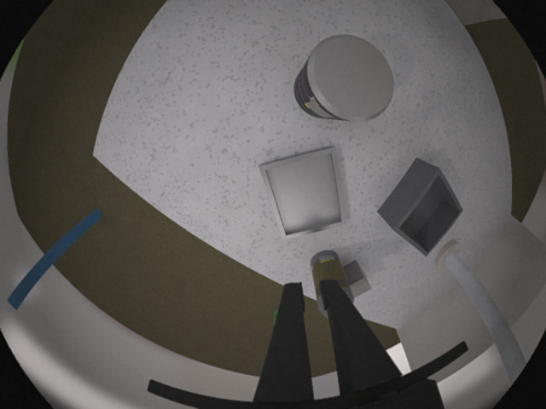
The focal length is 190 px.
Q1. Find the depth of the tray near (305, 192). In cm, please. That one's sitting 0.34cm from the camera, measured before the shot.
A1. That 0.34cm doesn't fit this picture. I'd estimate 26.4cm.

